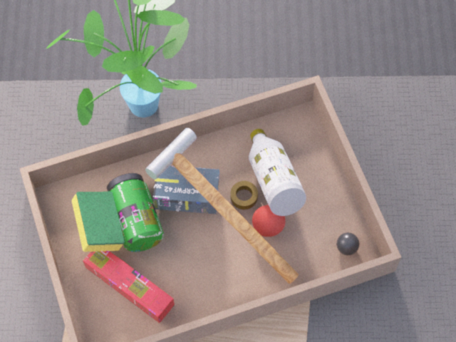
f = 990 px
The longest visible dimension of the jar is 0.15 m.
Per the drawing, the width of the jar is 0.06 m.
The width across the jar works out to 0.06 m.
